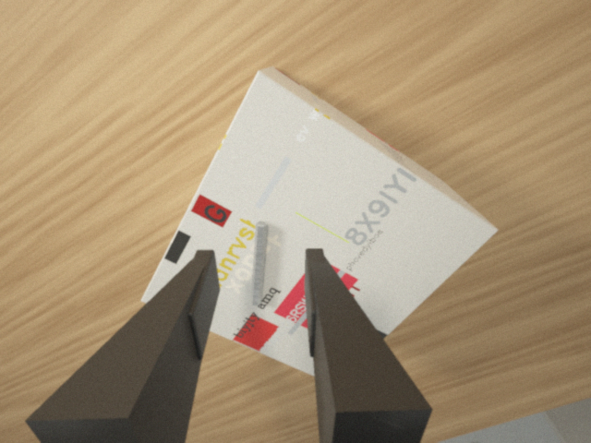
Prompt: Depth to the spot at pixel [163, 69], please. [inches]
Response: Maybe 8.9 inches.

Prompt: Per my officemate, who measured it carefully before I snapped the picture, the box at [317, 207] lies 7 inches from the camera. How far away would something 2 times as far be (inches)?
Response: It works out to 14 inches.

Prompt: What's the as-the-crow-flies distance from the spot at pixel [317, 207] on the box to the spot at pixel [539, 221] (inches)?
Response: It comes to 8.6 inches.

